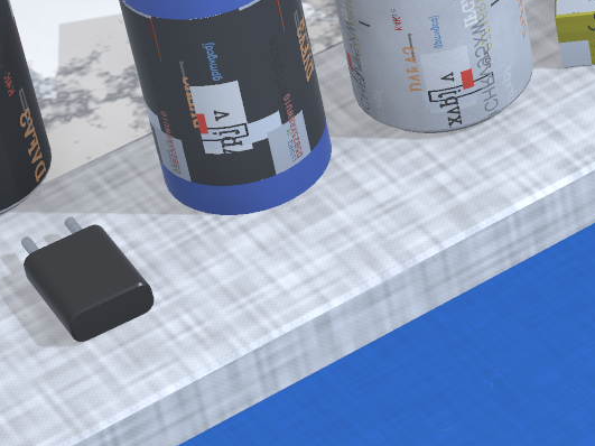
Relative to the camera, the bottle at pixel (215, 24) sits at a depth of 1.3 m.
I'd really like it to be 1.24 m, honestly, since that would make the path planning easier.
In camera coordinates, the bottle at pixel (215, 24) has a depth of 1.3 m.
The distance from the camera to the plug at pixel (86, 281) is 1.31 m.
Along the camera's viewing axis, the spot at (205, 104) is 1.32 m out.
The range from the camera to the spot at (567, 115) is 1.37 m.
